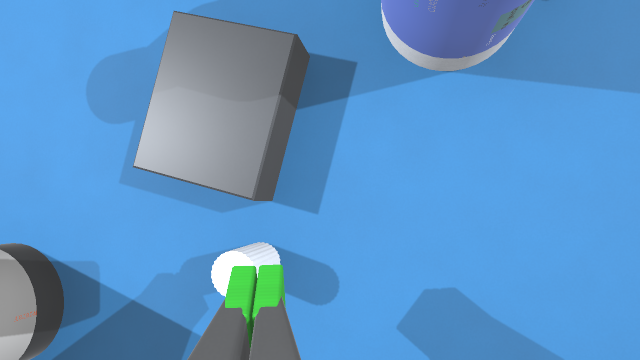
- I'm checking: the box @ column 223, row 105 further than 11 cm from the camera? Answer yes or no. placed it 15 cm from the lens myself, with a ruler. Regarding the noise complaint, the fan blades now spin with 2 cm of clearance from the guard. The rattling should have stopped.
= Yes.
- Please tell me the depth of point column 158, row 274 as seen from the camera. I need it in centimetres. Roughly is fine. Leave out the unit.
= 18
